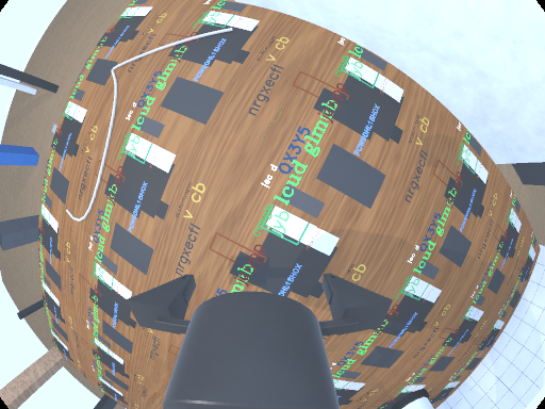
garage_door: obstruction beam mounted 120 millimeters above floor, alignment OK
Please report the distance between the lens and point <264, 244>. roughly 206 millimeters
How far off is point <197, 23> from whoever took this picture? roughly 184 millimeters
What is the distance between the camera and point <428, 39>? roughly 281 millimeters
